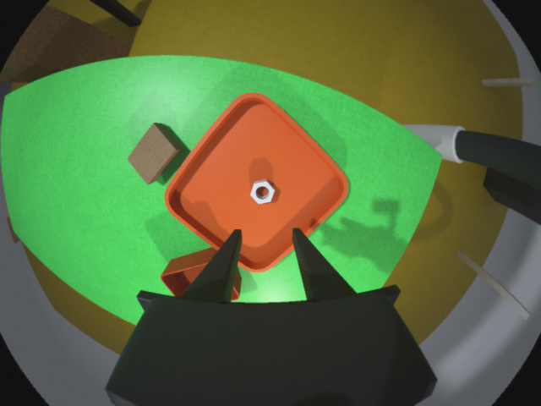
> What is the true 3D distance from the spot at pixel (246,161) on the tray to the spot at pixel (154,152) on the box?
My estimate is 146 mm.
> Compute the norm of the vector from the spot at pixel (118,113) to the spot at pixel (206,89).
Looks like 180 mm.
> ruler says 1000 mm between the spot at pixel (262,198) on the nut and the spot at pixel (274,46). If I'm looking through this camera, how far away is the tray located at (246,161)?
It's 275 mm away.
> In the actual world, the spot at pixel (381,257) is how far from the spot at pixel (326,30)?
I get 1228 mm.
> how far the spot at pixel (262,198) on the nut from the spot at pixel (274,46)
Using the given value, 1000 mm.
